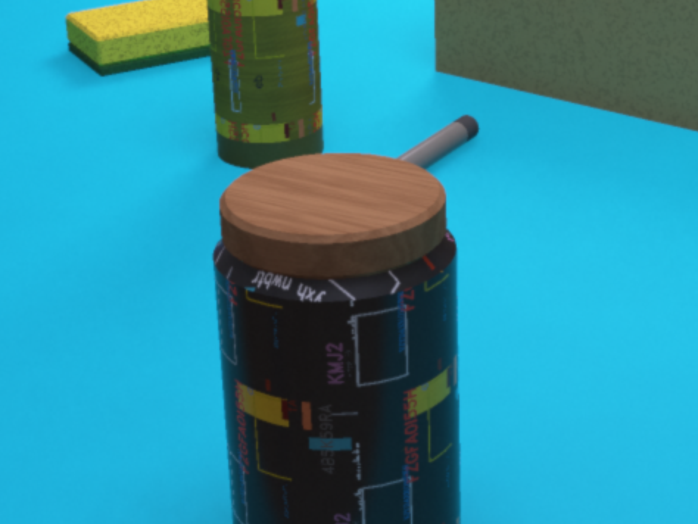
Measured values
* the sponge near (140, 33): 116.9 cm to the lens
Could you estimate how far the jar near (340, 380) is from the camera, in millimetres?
606 mm
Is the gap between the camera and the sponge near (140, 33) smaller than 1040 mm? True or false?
False
